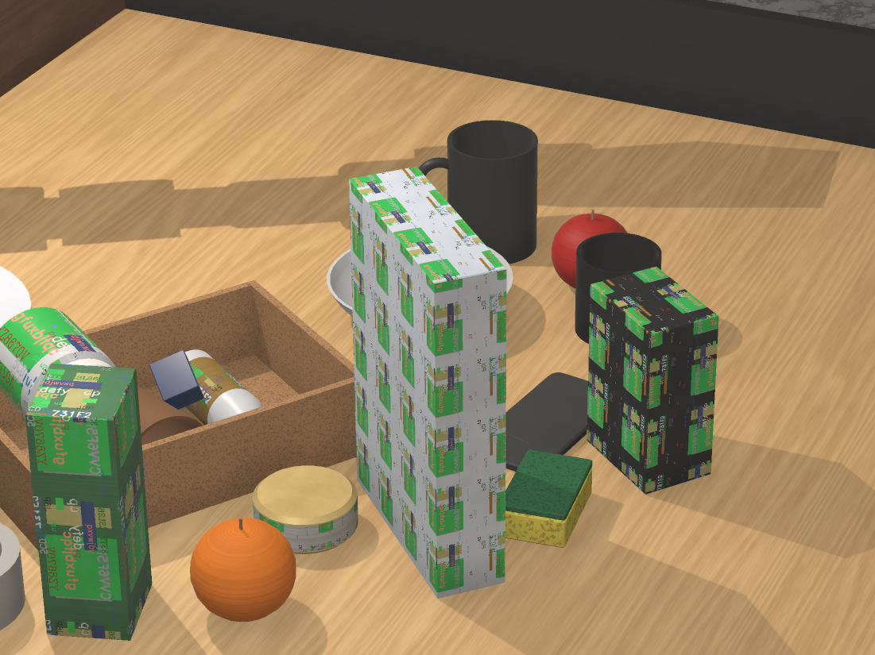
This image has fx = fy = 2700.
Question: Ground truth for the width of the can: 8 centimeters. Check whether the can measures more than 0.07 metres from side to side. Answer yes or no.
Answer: Yes.

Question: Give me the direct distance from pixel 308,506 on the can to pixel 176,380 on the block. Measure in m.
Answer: 0.18 metres.

